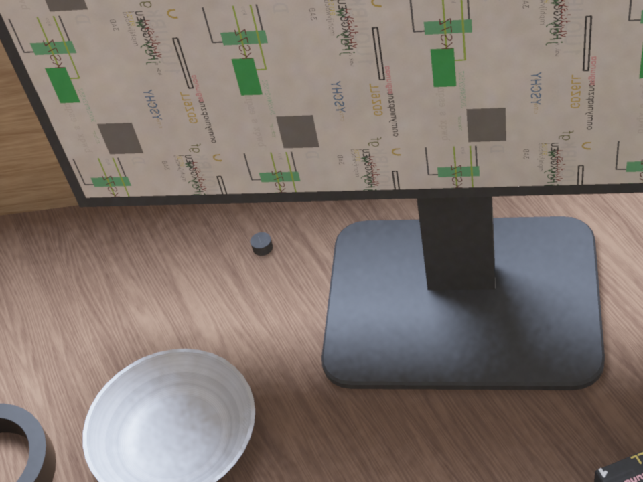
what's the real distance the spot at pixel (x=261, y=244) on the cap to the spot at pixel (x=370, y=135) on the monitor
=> 9.1 inches
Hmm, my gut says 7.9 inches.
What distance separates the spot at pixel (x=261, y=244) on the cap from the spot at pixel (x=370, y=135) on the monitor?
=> 9.1 inches
